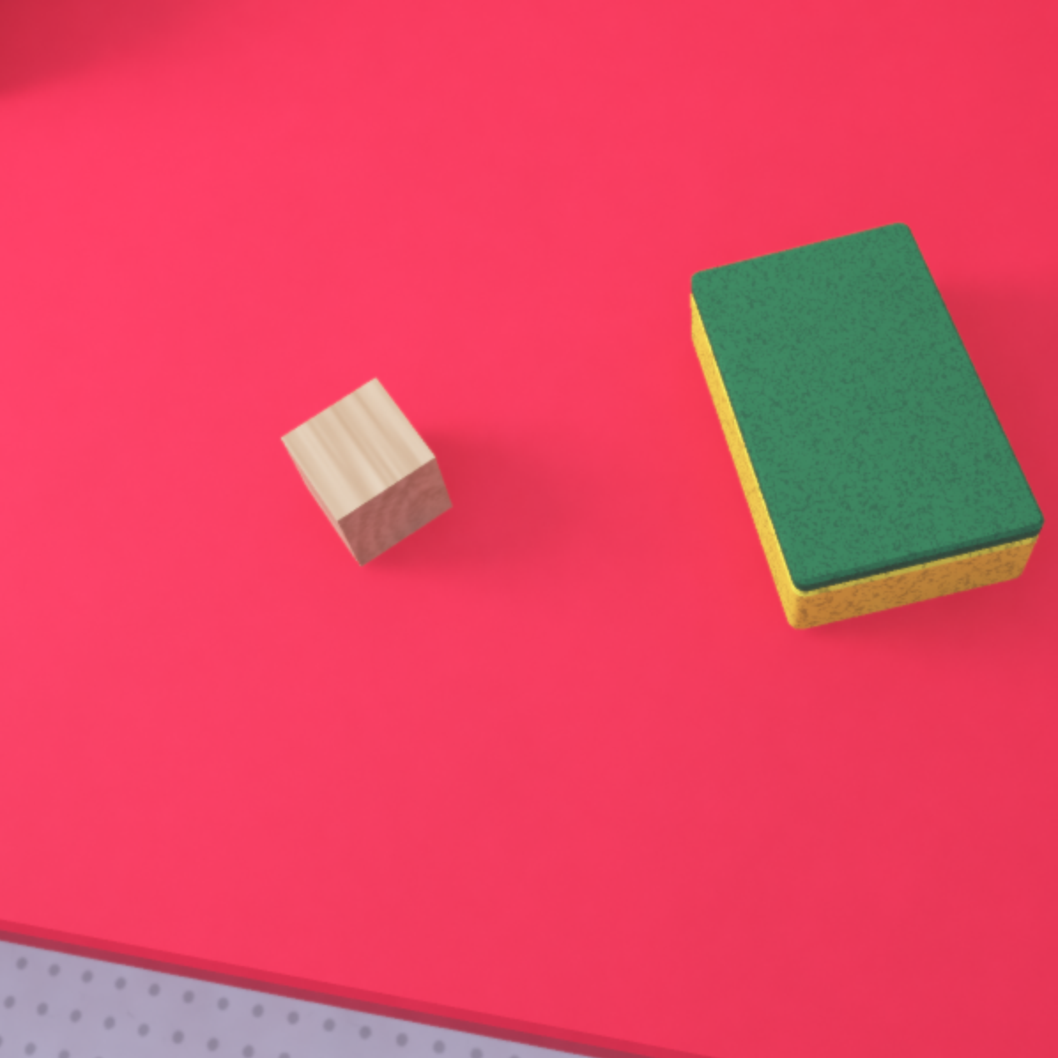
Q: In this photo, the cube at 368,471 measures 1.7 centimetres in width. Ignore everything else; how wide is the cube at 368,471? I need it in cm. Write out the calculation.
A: Real span = 1.7 cm, as given
There's nothing to calculate: the width is 1.7 cm.
